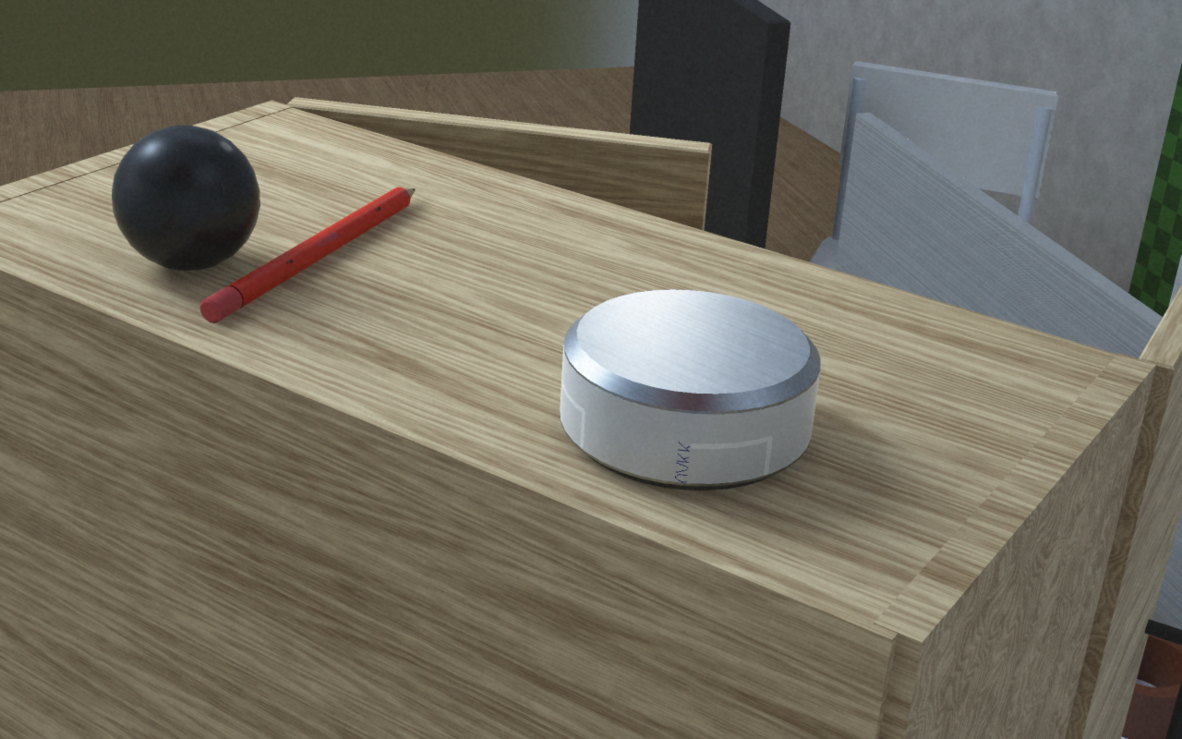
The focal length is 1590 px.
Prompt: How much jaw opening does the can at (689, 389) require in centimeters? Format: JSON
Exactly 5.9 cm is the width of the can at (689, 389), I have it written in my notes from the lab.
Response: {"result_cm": 5.9}

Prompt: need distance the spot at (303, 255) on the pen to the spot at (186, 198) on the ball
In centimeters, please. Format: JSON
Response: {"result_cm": 4}

